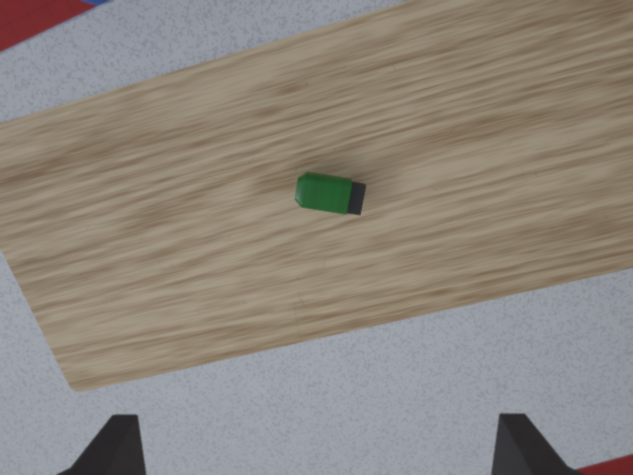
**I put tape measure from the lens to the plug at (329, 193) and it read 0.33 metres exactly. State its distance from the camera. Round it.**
You said it's 0.33 metres.

